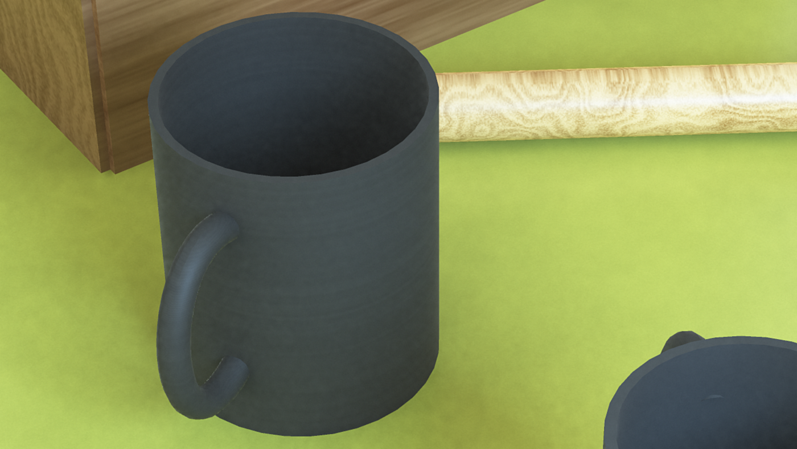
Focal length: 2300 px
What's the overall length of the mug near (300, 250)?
132 millimeters
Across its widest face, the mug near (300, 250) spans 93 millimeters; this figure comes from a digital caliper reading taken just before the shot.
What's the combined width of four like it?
372 millimeters
